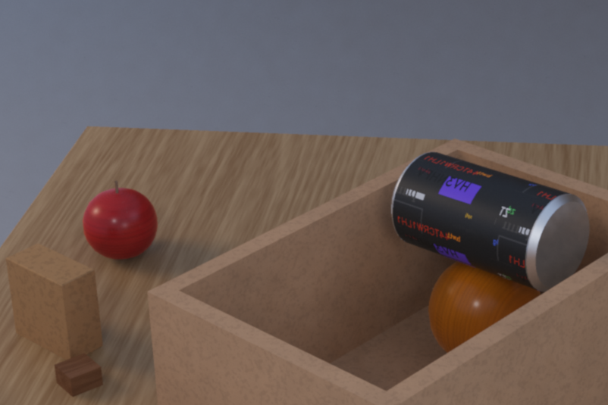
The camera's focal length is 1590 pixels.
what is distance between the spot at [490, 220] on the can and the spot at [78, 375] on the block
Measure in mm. 306 millimeters.
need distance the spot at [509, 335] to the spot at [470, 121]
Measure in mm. 2187 millimeters.
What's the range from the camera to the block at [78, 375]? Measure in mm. 1100 millimeters.
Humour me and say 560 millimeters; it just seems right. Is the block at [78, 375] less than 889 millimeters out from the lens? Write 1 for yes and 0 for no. 0
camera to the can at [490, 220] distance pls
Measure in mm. 1028 millimeters.
